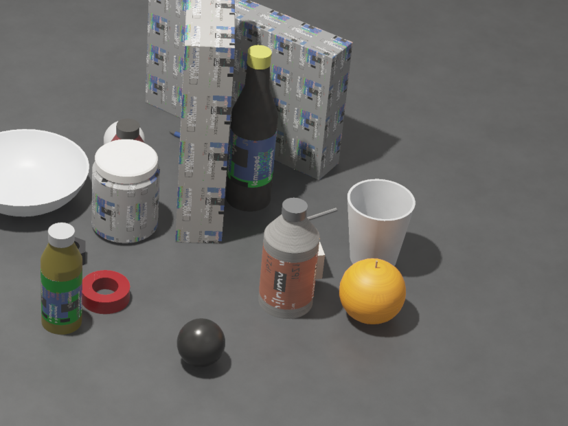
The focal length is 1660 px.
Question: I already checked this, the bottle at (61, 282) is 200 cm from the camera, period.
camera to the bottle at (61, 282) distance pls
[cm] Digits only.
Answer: 200

